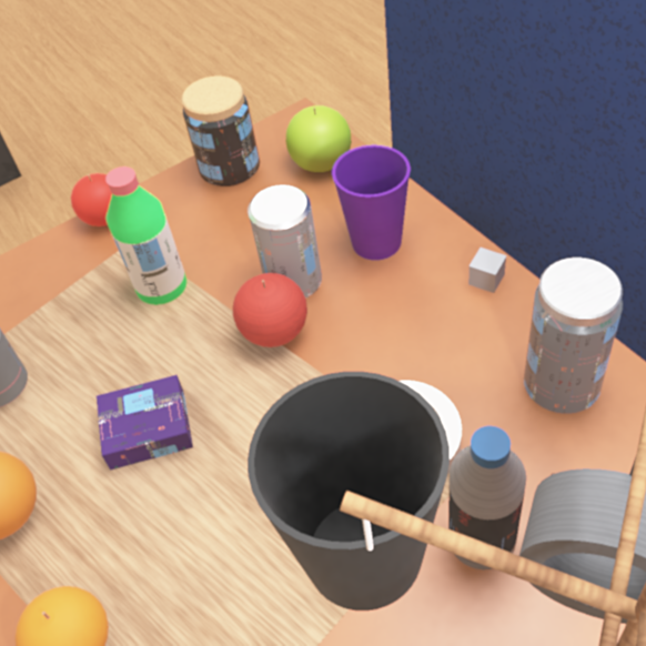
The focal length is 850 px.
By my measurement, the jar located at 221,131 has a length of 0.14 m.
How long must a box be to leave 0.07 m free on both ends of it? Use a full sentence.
That comes to 0.28 m.
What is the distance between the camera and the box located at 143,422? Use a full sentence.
Along the camera's viewing axis, the box located at 143,422 is 0.88 m out.
